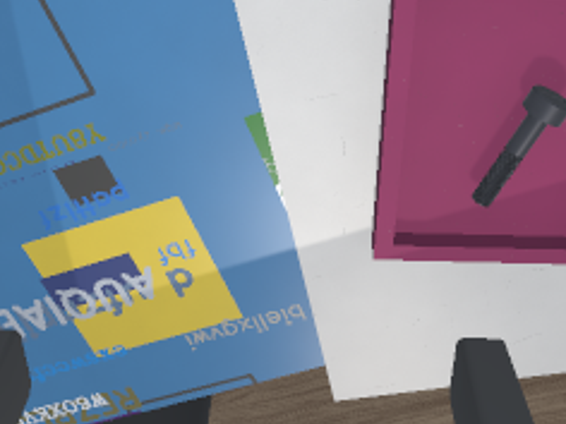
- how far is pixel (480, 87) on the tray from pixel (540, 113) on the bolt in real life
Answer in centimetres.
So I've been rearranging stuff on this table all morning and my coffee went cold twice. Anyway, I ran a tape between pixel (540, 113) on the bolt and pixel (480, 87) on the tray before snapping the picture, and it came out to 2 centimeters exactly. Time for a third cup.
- 2 centimeters
